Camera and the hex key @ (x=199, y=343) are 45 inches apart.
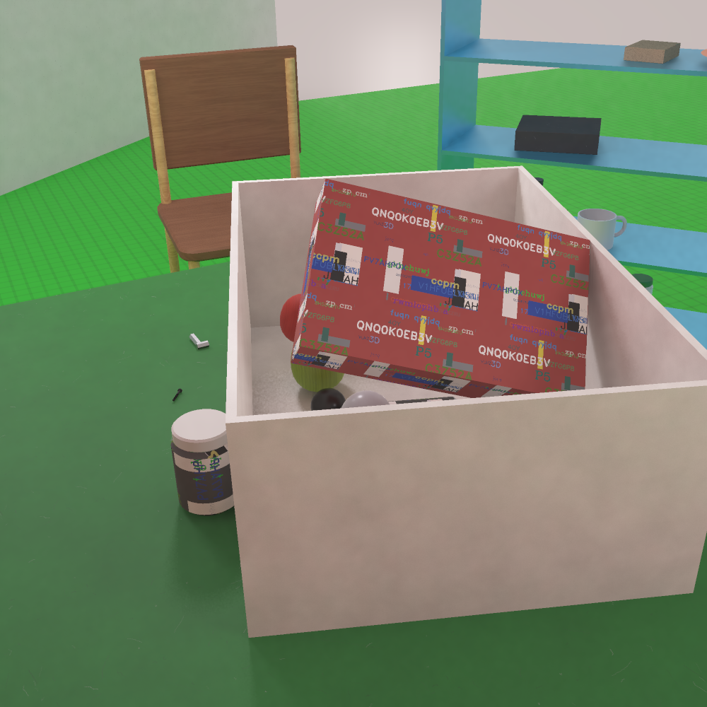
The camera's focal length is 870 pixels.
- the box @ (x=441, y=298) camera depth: 33 inches
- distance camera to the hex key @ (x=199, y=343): 45 inches
